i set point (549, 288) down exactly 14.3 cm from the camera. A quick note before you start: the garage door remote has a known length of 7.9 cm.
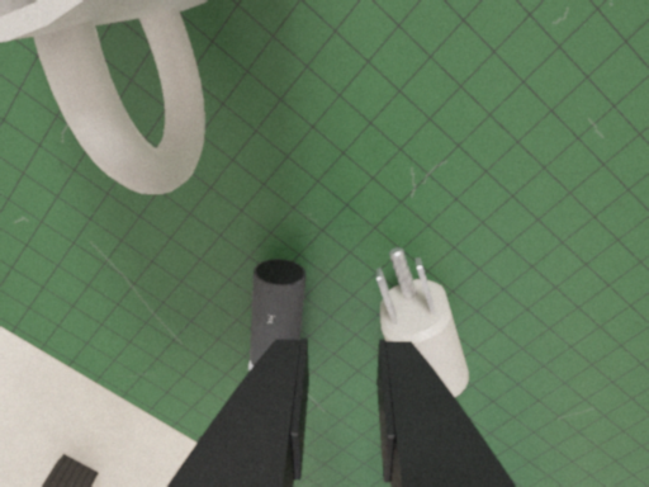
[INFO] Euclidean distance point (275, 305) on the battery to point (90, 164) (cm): 6.1
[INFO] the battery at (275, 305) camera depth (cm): 13.3
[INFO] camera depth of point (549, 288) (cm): 14.3
